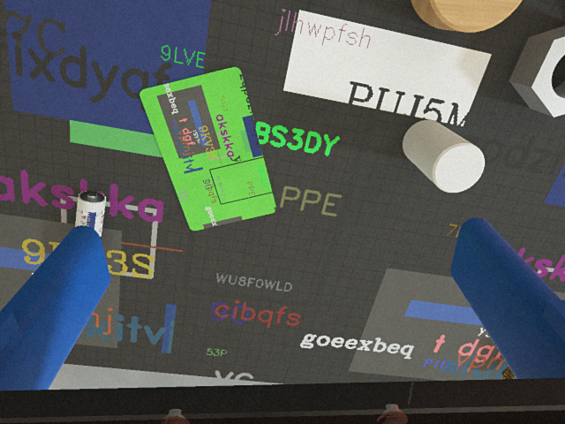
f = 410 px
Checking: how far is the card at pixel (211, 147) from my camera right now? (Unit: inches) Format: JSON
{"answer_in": 8.9}
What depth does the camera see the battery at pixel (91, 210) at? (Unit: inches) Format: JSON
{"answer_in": 8.8}
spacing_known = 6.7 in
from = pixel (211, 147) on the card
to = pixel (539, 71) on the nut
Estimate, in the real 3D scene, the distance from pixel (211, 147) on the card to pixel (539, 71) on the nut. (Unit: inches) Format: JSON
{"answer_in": 6.7}
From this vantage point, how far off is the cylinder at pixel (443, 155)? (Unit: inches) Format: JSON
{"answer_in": 7.4}
